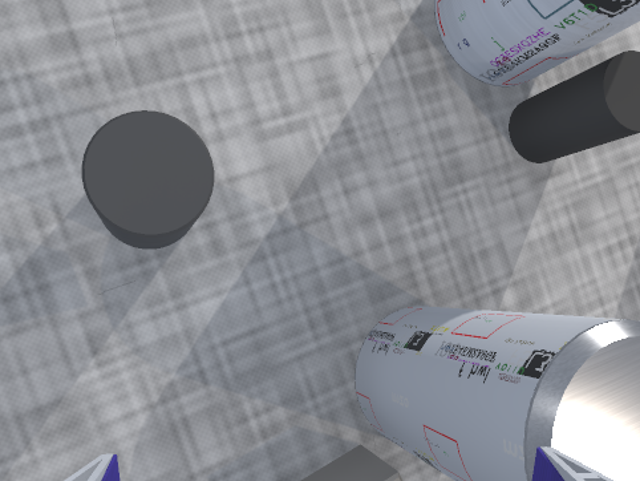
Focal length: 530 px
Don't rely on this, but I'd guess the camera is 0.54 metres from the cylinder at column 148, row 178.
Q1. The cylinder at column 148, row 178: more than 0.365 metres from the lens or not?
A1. No.

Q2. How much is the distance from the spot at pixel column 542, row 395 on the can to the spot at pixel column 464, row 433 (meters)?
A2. 0.033 metres.

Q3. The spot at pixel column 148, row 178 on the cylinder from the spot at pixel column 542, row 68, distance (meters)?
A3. 0.195 metres.

